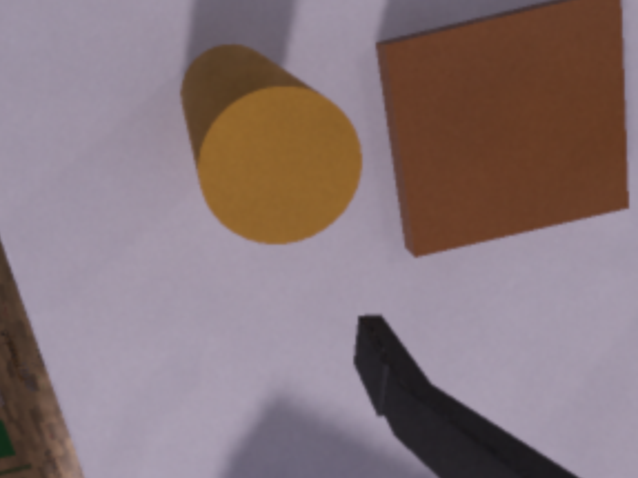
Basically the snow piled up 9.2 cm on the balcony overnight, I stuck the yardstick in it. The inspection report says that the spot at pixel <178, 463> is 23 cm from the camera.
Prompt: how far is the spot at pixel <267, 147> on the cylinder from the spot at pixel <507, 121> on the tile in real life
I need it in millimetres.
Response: 110 millimetres

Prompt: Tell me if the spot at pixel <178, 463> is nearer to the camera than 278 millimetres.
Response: Yes

